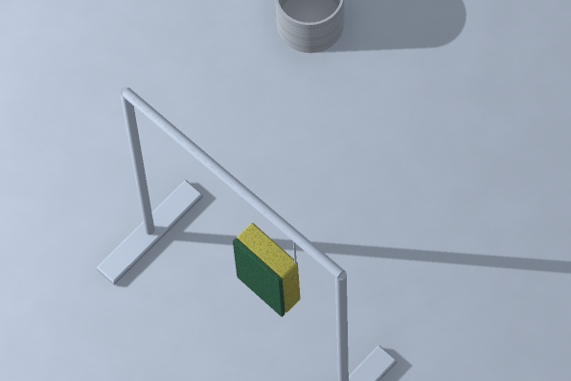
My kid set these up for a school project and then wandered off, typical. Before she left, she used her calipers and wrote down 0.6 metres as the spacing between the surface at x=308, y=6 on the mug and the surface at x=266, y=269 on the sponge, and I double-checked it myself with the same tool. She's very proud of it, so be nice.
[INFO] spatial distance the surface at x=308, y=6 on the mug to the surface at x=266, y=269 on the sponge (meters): 0.6
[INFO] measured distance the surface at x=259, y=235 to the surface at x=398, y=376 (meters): 0.38
